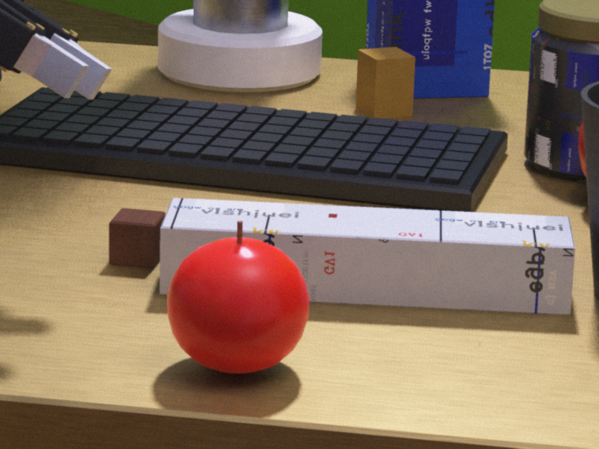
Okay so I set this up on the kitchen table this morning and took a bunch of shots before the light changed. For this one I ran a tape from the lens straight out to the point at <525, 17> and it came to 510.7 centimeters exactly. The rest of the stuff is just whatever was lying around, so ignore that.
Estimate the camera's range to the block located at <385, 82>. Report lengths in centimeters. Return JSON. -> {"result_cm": 162.1}
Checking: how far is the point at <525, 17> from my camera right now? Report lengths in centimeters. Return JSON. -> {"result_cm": 510.7}
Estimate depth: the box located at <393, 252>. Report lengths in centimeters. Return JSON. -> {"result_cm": 122.7}
